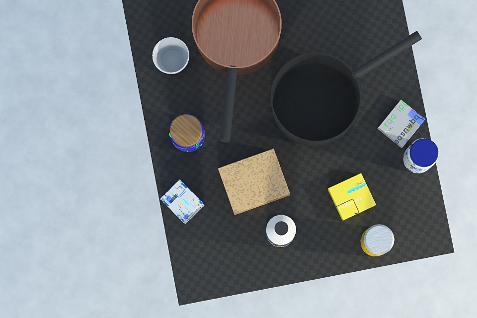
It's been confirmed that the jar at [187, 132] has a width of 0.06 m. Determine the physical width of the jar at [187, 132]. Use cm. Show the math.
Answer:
Actual span: about 6.0 cm (your figure)
So the width is 6.0 cm.
